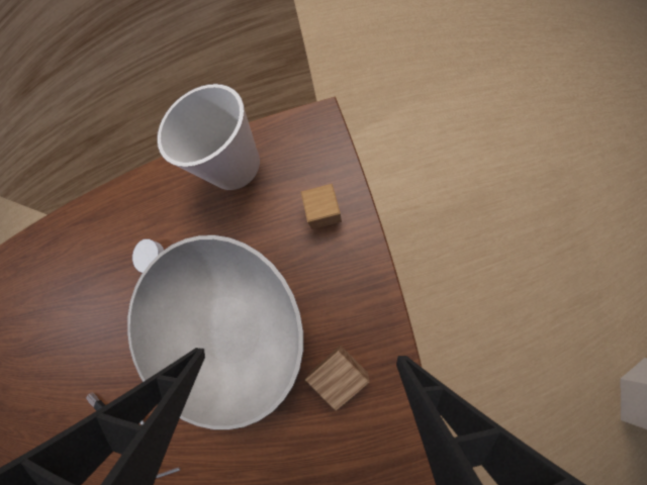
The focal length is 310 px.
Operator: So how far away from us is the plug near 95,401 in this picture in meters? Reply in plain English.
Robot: Its depth is about 0.256 m.
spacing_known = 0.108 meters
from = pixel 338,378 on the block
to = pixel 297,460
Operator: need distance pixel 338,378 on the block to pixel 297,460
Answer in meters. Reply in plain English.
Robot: 0.108 m
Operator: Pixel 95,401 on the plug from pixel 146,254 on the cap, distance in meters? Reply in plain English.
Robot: It comes to 0.197 m.
